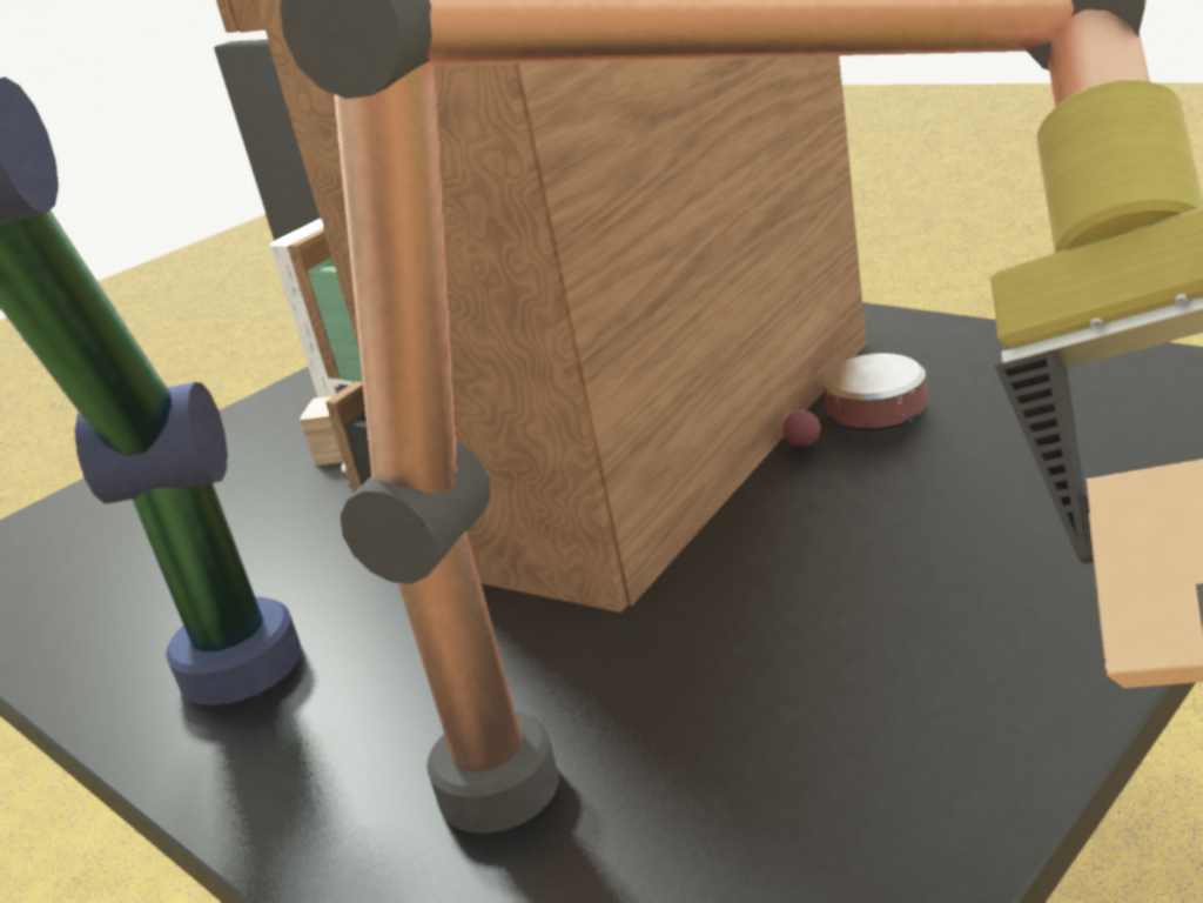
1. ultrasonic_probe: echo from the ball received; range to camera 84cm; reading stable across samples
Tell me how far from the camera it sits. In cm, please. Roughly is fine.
84cm
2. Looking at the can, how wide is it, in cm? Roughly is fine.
7cm
